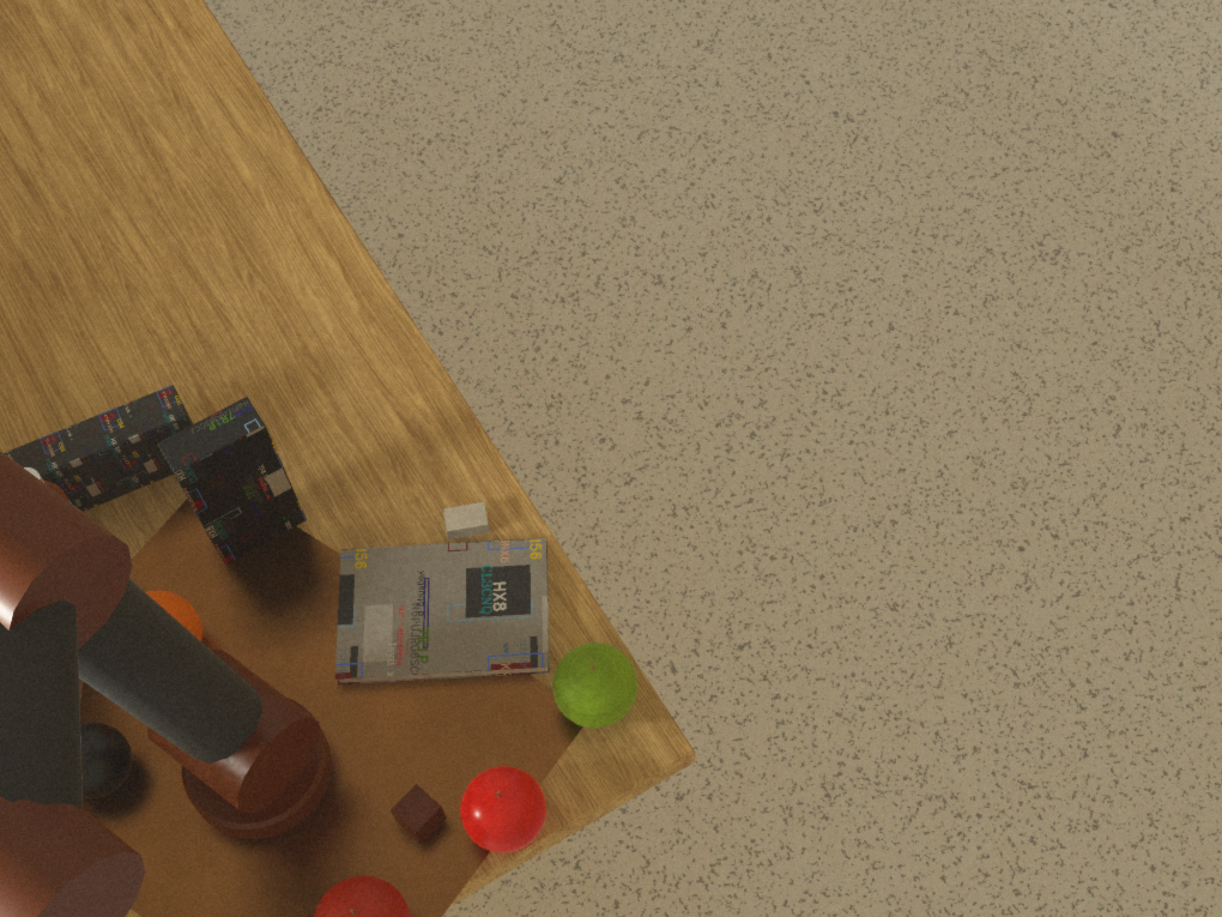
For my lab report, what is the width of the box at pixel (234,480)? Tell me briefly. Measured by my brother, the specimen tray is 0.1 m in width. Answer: 0.09 m, roughly.
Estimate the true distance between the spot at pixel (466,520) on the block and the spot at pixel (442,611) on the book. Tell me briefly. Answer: Estimated: 0.1 m.
